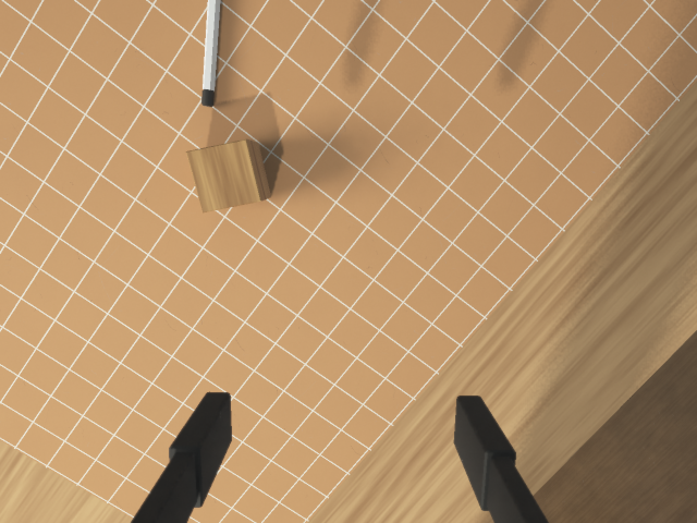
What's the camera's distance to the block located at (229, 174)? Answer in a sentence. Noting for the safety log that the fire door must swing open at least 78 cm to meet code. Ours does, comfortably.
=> Relative to the camera, the block located at (229, 174) sits at a depth of 23.8 cm.
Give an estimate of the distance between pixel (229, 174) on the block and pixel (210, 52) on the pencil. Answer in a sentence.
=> Measured point to point, pixel (229, 174) on the block and pixel (210, 52) on the pencil are 7.7 cm apart.
